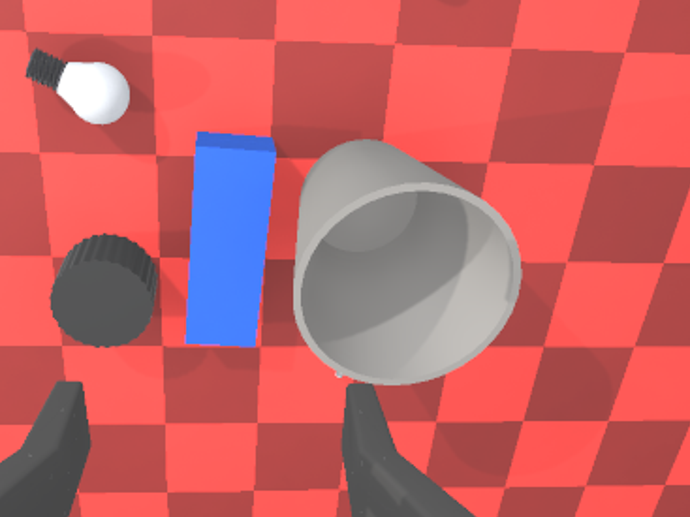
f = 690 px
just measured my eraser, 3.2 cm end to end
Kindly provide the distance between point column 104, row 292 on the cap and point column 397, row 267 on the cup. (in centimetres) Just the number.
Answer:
14
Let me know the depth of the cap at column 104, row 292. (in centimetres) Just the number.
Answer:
31.3
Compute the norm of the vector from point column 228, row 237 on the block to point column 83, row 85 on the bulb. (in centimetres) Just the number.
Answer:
9.1
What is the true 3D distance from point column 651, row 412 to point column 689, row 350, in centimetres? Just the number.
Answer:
4.6
